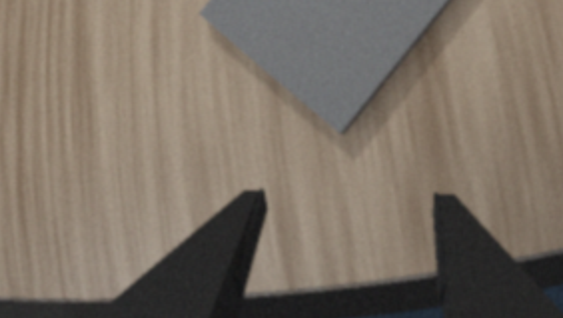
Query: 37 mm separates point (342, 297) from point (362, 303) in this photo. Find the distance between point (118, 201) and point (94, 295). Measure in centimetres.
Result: 4.2
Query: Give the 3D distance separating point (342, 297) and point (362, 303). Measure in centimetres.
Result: 3.7
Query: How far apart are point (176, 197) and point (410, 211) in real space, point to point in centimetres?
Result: 8.6
